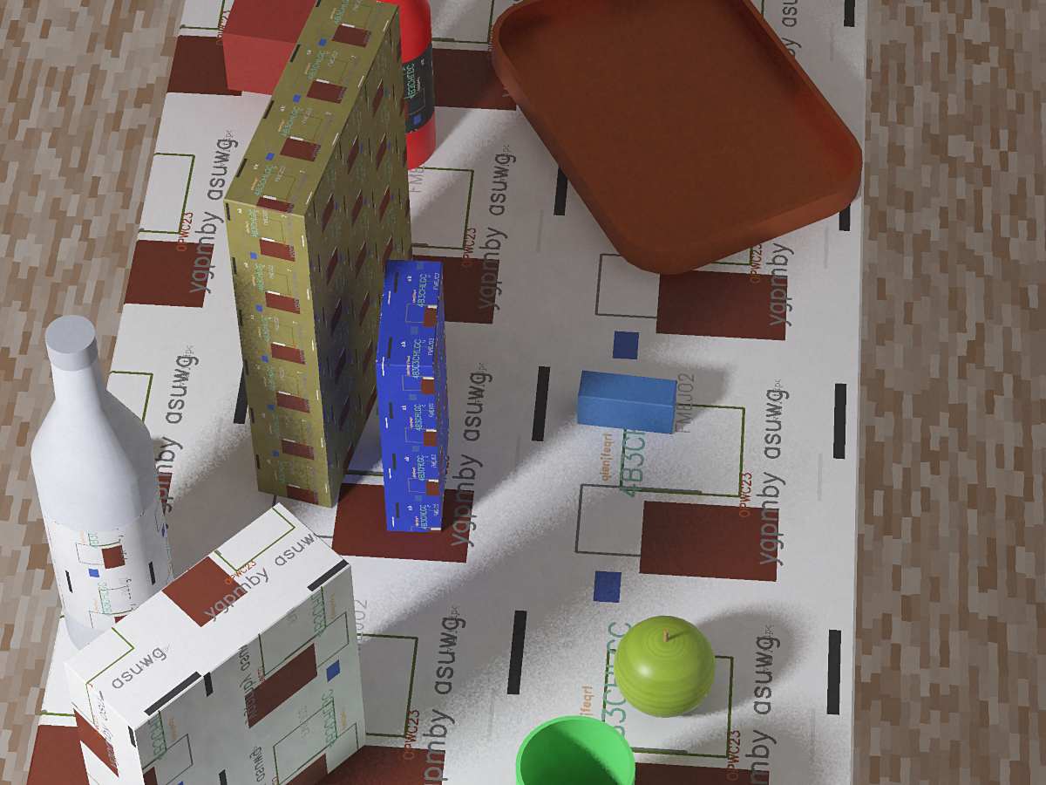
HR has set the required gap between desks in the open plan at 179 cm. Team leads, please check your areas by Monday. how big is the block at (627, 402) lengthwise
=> around 7 cm
